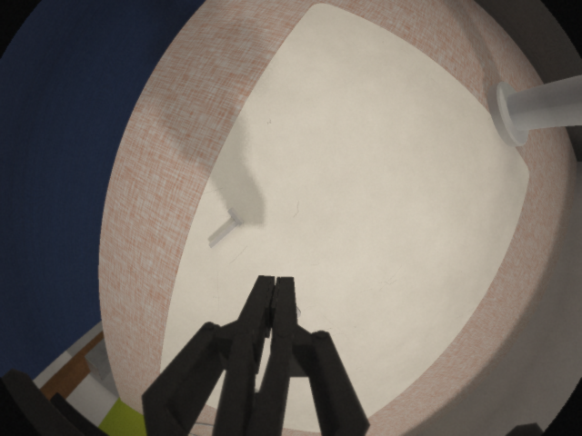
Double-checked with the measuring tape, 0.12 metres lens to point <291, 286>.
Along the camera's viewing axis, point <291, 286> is 0.12 metres out.
